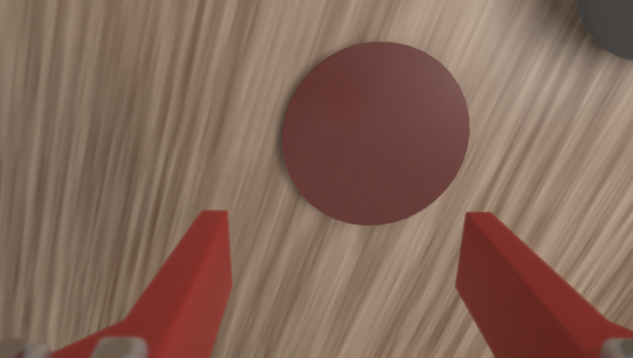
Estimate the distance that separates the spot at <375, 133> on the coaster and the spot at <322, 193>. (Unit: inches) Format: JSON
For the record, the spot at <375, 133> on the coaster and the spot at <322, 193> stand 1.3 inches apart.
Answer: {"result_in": 1.3}
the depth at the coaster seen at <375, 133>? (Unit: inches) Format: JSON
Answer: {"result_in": 6.6}
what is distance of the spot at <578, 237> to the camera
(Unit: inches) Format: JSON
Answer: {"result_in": 7.7}
